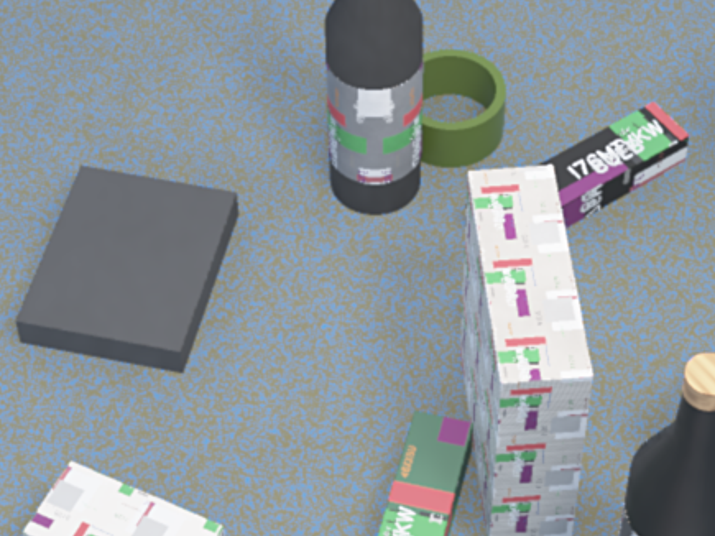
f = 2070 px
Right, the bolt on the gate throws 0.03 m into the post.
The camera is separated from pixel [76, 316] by 1.61 m.
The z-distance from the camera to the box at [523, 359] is 1.35 m.
